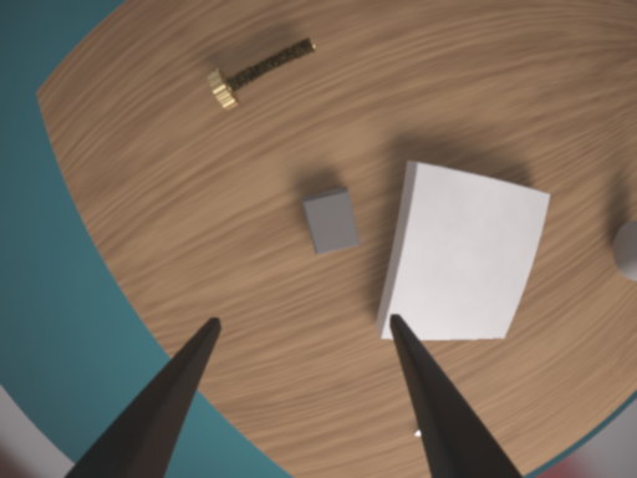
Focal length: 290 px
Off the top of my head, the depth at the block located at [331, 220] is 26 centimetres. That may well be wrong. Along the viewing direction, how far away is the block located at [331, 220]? 18.9 centimetres
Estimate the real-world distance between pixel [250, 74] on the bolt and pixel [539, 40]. 24.3 centimetres
